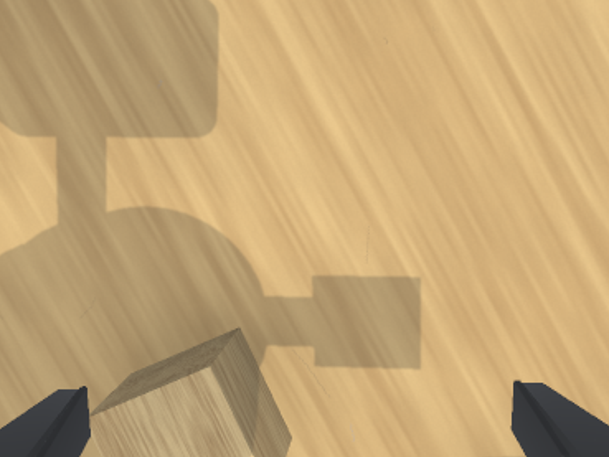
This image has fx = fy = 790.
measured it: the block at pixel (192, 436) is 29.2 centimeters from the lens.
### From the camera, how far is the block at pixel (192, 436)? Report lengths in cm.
29.2 centimeters

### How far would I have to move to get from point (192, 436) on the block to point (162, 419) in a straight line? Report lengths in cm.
1.3 centimeters

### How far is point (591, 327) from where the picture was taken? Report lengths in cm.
32.2 centimeters

